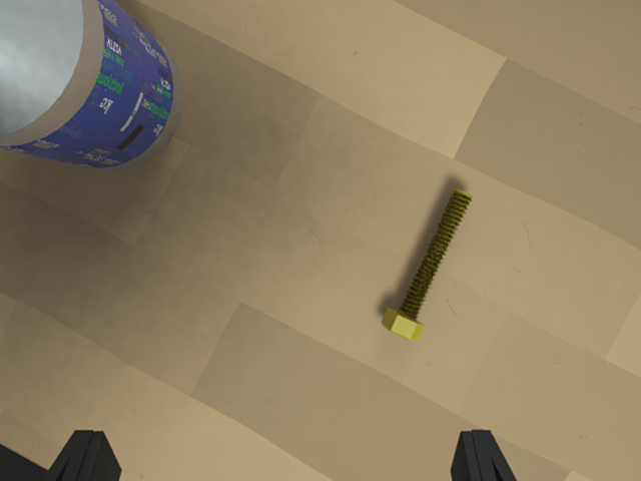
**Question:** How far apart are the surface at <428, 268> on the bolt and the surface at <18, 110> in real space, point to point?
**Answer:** Roughly 0.165 metres

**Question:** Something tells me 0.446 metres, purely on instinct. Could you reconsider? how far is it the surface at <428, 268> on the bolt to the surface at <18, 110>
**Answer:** Roughly 0.165 metres

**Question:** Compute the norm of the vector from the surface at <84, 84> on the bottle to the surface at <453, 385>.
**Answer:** Roughly 0.193 metres

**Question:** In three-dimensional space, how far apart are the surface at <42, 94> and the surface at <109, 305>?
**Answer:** Roughly 0.127 metres

